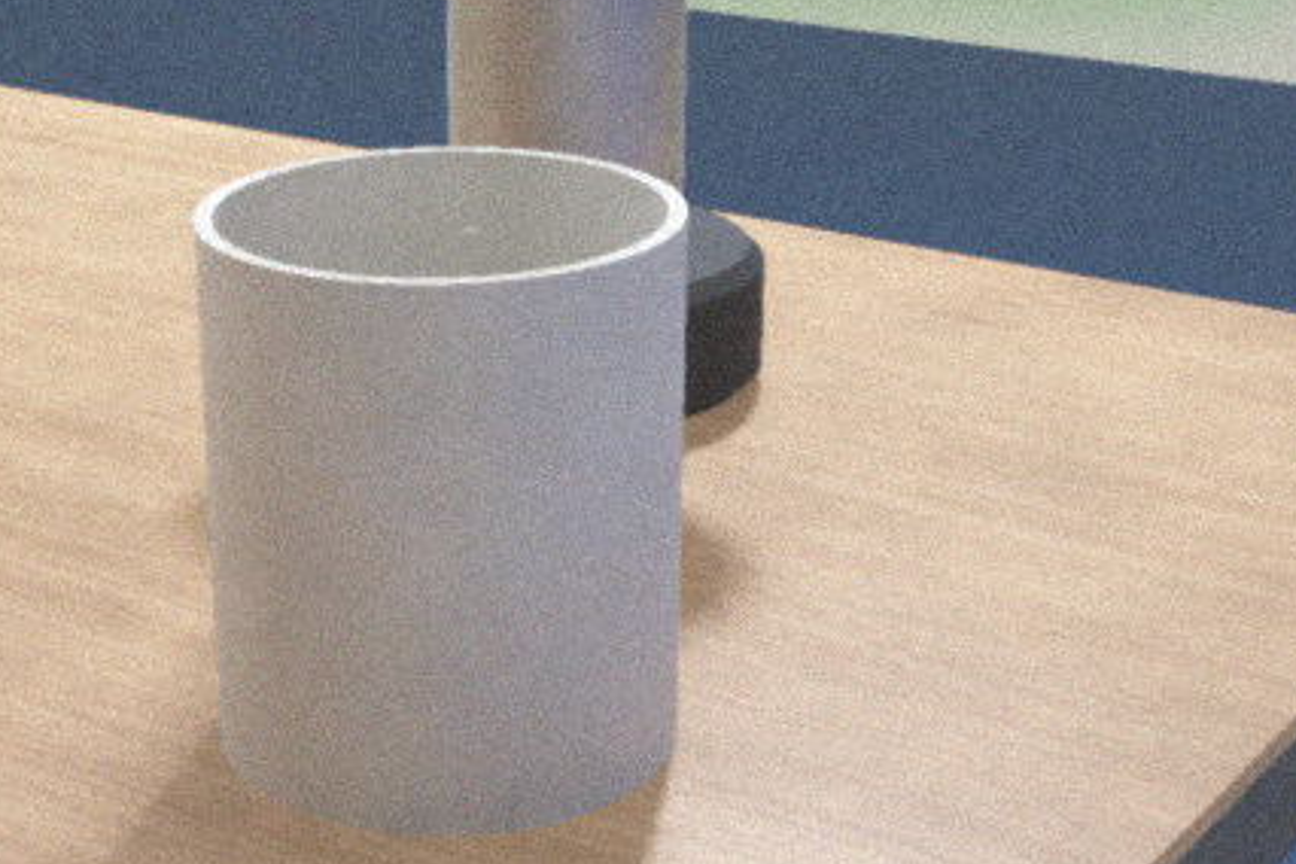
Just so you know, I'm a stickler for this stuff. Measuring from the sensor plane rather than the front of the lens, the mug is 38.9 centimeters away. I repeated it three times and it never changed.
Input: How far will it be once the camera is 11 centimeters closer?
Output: That comes to 27.9 centimeters.
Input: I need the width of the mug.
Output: 7.4 centimeters
